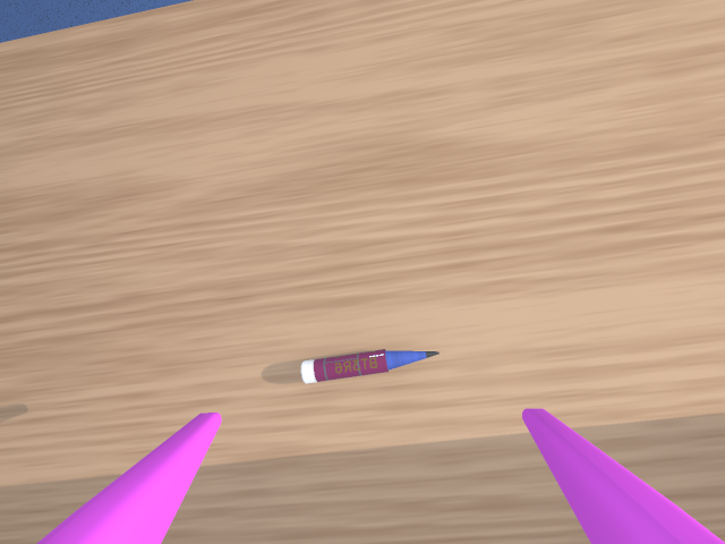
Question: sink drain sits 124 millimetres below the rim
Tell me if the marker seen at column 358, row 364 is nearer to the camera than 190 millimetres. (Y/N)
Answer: N.

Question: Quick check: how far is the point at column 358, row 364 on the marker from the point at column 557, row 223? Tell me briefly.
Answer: About 152 millimetres, straight-line.

